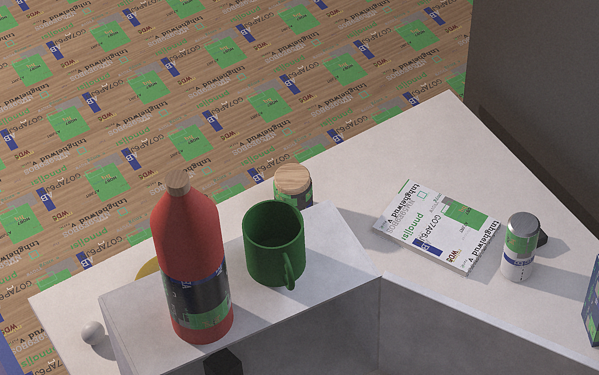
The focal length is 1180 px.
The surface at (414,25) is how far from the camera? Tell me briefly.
About 343 cm.

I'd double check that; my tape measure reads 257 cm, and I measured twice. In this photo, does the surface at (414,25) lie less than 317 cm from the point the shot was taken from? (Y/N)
Y

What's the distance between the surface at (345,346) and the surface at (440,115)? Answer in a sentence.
I get 41 cm.

